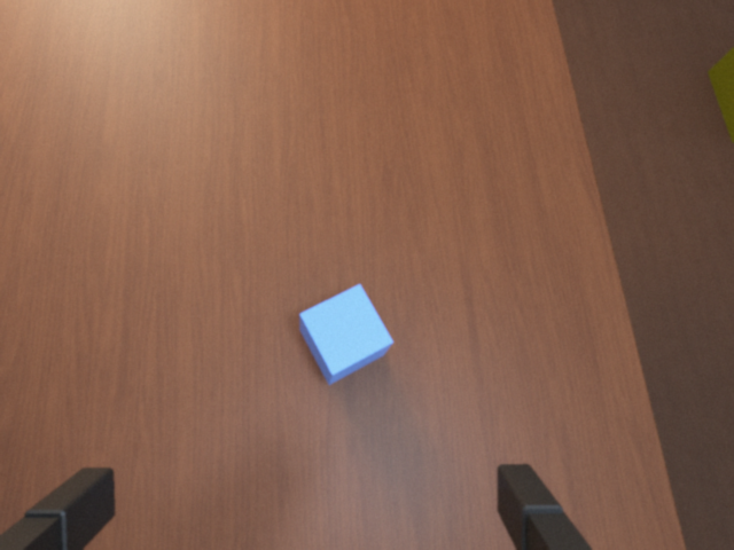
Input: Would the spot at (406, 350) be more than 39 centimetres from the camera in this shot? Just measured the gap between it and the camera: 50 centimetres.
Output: yes
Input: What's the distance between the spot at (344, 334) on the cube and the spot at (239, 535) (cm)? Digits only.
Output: 19
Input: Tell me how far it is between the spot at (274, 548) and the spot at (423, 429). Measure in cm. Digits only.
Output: 16
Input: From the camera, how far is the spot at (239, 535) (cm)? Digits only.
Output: 43
